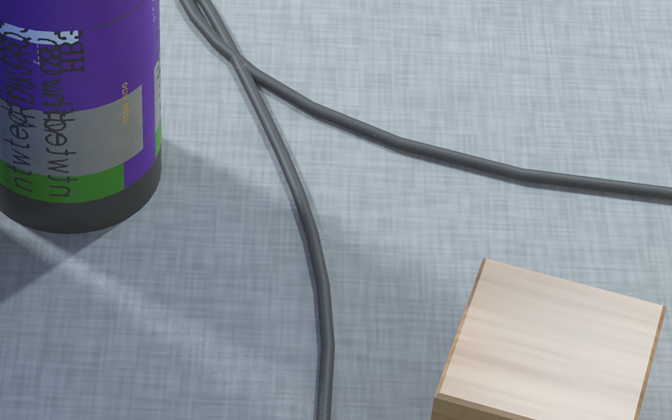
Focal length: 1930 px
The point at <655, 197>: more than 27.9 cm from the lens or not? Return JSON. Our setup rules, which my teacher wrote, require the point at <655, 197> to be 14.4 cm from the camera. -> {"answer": true}
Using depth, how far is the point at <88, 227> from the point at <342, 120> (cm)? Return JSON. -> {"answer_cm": 10}
